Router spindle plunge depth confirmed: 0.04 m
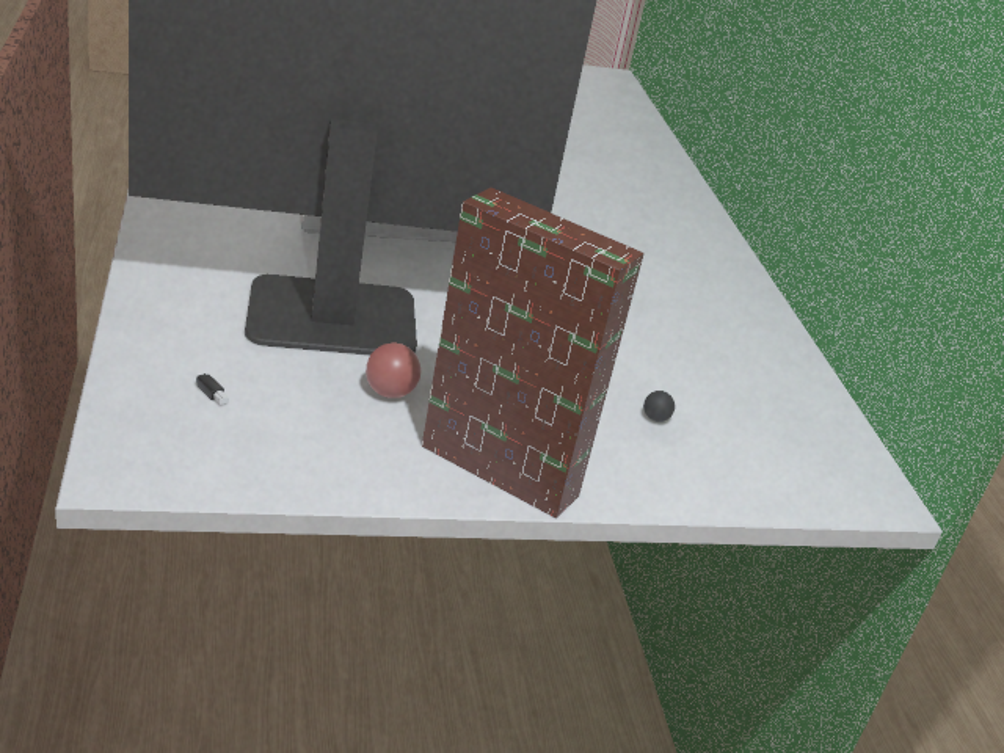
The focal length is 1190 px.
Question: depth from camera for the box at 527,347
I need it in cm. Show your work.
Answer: Real size ≈ 19.2 cm
Edges: (441, 331), (611, 376)
Size in the image = √((611 − 441)² + (376 − 331)²) = 176 px
Distance from the camera = focal length × real size ÷ size in the image = 1190 × 19.2 ÷ 176 = 129.8 cm
